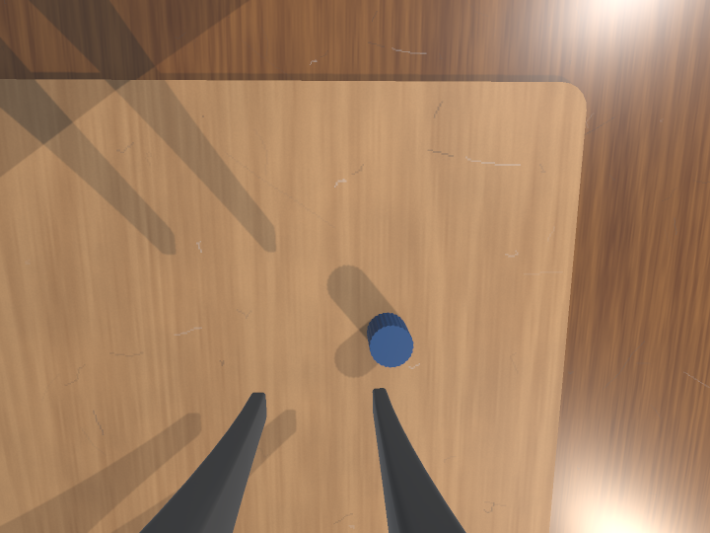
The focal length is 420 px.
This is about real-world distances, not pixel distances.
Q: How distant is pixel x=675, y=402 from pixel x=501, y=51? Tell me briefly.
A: Around 0.193 metres.
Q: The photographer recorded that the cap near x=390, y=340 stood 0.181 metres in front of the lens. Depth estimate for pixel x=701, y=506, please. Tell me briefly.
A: 0.227 metres.
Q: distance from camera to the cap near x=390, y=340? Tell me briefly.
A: 0.181 metres from the camera.
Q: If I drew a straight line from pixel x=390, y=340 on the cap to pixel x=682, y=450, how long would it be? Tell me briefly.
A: Straight line: 0.173 metres.
